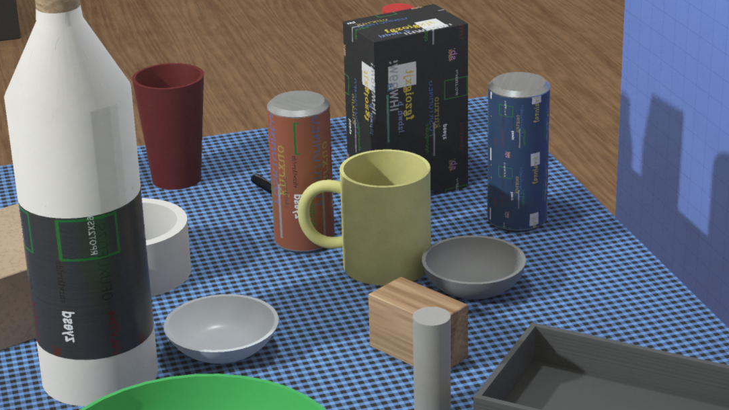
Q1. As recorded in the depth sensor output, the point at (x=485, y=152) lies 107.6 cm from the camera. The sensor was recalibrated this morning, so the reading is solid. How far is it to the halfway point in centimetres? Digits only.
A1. 53.8

